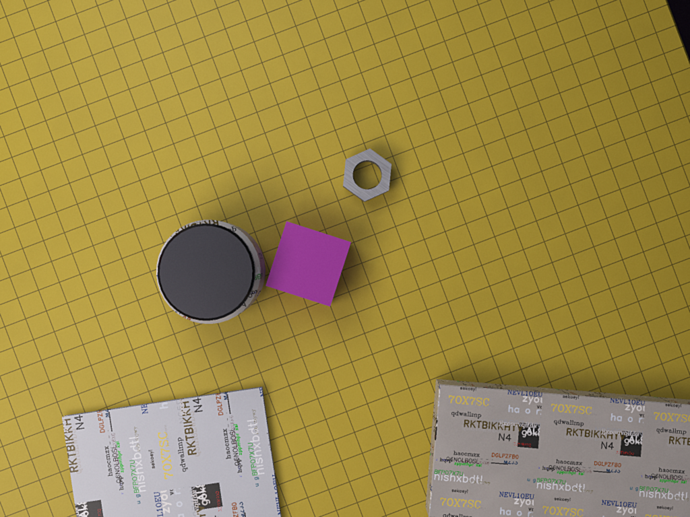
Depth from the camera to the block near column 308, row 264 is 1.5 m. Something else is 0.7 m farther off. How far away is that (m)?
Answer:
2.2 m
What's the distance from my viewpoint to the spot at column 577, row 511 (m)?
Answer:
1.511 m
